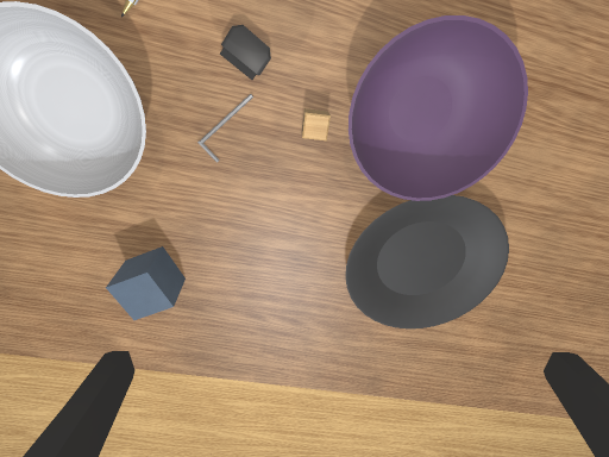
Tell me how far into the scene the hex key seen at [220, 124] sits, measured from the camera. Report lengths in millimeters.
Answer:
322 millimetres.
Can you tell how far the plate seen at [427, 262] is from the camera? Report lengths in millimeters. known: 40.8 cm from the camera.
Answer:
408 millimetres.
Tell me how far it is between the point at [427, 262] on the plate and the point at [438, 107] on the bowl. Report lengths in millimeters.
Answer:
177 millimetres.
